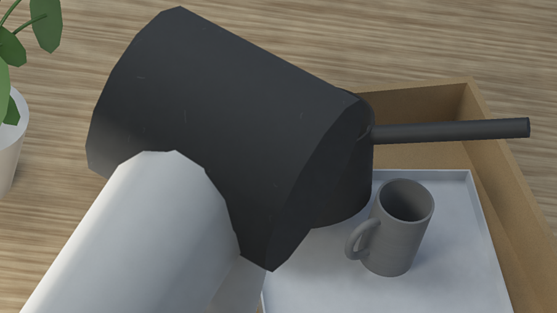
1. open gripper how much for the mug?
0.06m.
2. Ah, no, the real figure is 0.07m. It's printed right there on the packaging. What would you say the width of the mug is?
0.07m.
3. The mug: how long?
0.12m.
